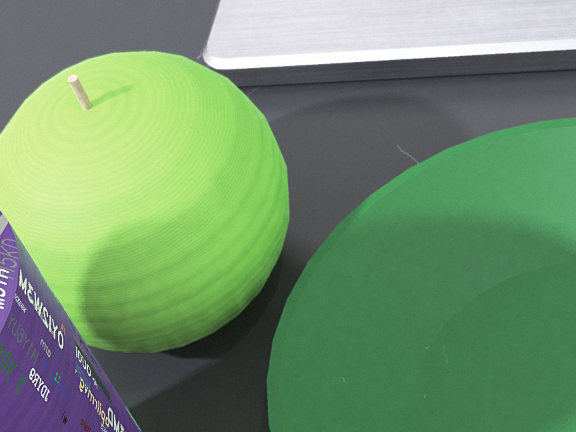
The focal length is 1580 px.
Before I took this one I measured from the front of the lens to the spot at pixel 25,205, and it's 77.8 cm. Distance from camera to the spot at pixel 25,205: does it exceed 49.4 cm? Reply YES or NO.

YES.

